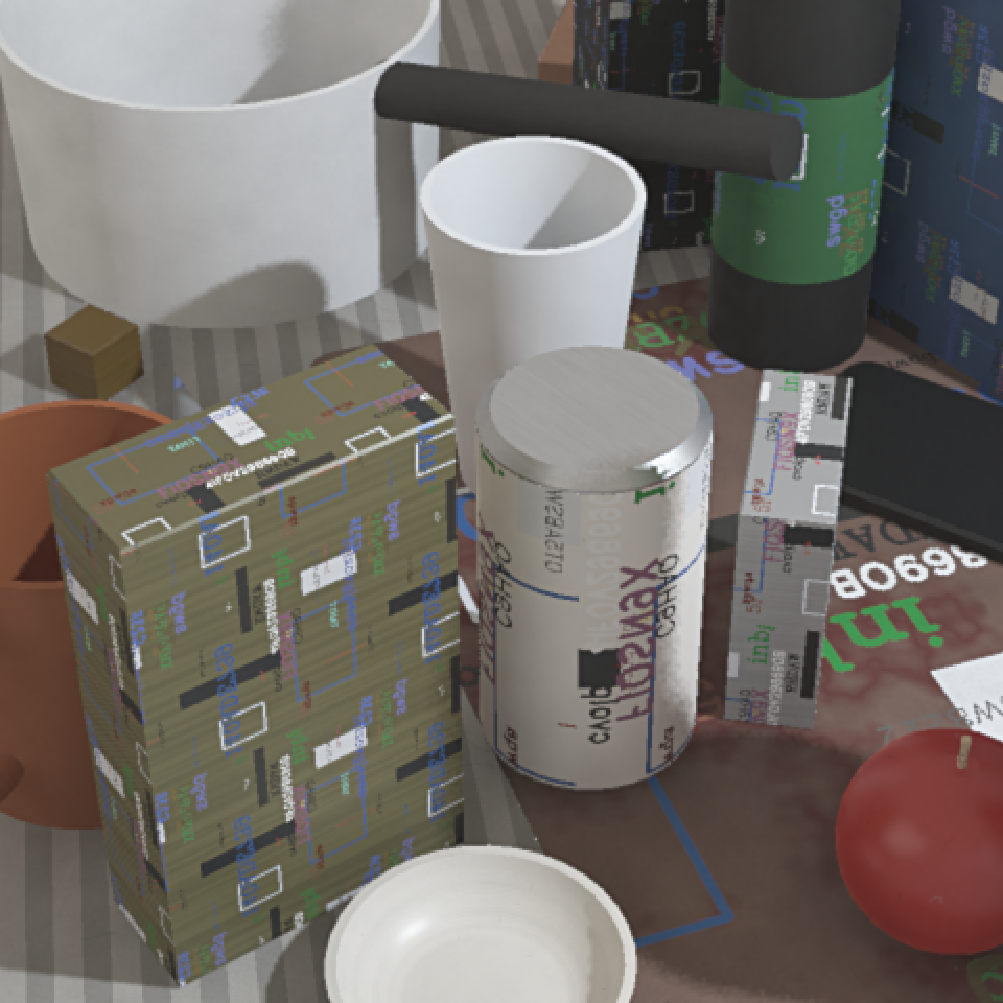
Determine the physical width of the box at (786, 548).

2.7 cm

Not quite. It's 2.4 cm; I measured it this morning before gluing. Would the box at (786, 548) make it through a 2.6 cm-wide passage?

yes

